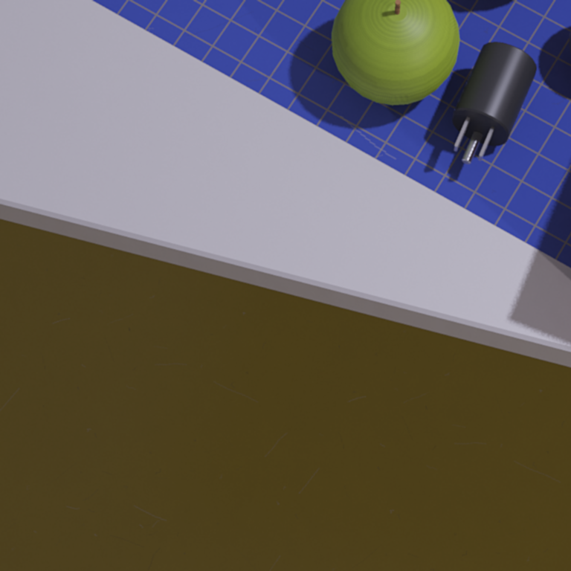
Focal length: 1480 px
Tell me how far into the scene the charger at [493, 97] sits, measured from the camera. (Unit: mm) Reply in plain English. Roughly 708 mm from the viewpoint.
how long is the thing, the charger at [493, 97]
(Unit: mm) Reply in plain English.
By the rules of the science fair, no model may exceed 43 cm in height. It comes to about 61 mm.
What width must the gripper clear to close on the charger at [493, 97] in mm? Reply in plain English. Roughly 29 mm.
